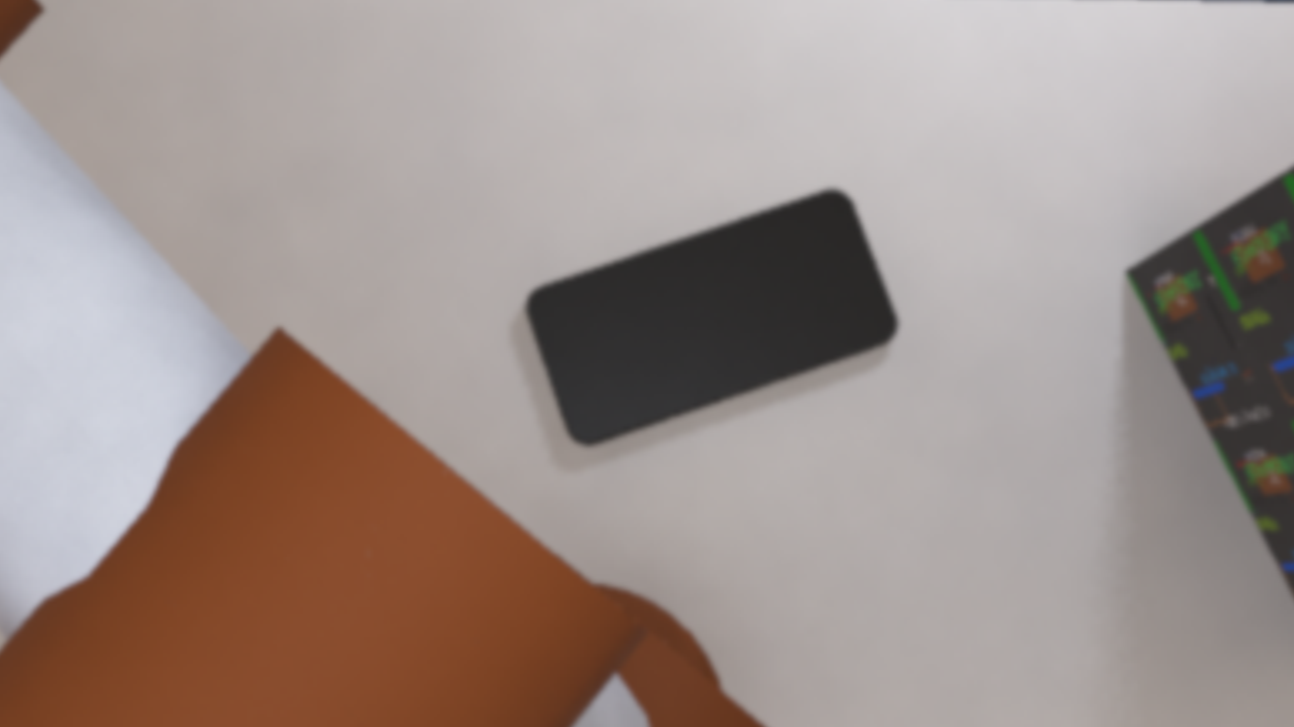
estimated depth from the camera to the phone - 68.8 centimetres
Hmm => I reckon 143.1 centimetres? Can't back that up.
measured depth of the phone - 68.8 centimetres
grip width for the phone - 7.4 centimetres
